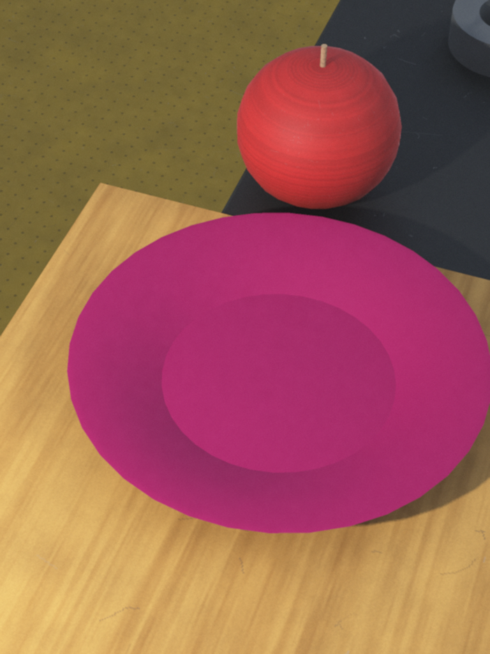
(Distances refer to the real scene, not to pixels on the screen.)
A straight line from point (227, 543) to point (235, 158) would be 1199 millimeters long.
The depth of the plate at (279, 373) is 529 millimeters.
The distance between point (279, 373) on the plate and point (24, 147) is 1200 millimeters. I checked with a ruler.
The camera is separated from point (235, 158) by 1666 millimeters.
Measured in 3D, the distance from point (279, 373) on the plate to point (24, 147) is 1200 millimeters.
